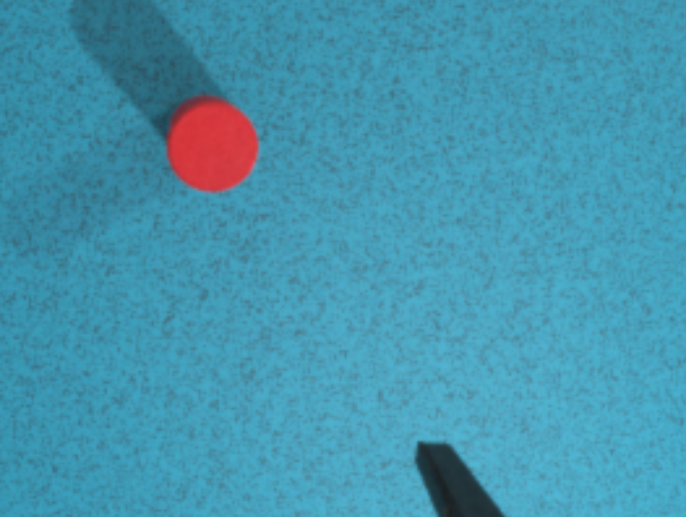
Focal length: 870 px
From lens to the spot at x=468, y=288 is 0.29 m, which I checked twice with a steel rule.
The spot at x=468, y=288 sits 0.29 m from the camera.
